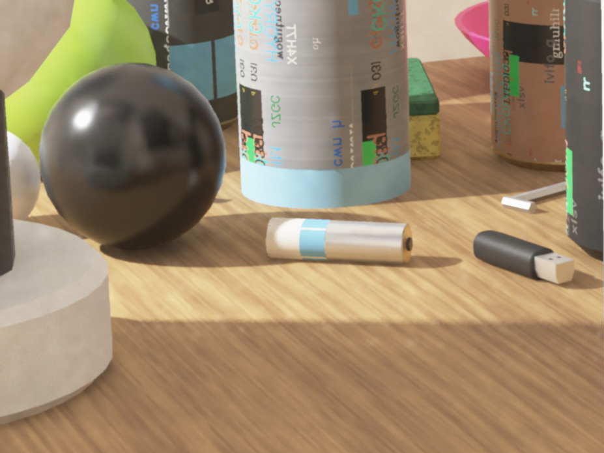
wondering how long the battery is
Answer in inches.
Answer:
Roughly 2.1 inches.
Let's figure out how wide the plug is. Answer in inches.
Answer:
Roughly 0.4 inches.
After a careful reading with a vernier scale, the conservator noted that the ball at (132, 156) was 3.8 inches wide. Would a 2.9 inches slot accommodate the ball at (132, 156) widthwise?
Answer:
No.
